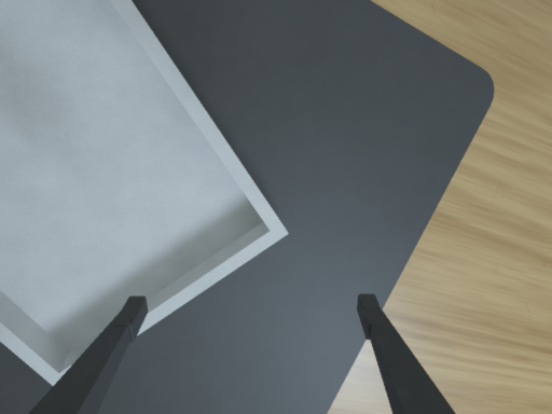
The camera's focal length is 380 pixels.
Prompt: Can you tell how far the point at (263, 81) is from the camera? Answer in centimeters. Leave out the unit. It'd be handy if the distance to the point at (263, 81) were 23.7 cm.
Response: 19.9

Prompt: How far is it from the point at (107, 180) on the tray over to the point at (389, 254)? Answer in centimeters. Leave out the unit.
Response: 17.4

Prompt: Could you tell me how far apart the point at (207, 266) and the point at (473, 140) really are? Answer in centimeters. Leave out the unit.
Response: 17.8

